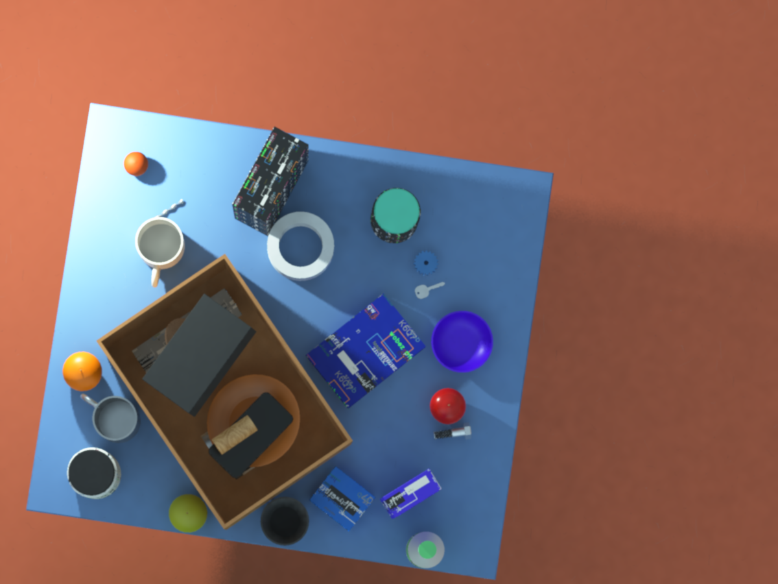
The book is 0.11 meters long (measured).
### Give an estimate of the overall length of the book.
0.11 meters

